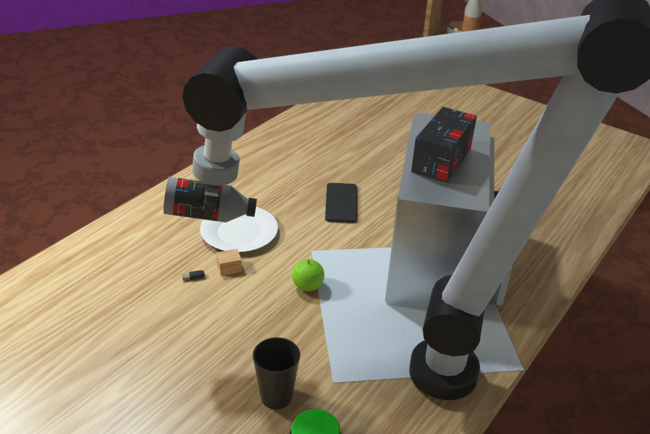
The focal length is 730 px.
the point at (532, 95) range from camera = 378 cm
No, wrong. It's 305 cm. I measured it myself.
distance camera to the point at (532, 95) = 305 cm
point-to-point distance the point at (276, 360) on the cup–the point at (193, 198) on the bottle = 24 cm
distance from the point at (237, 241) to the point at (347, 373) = 33 cm
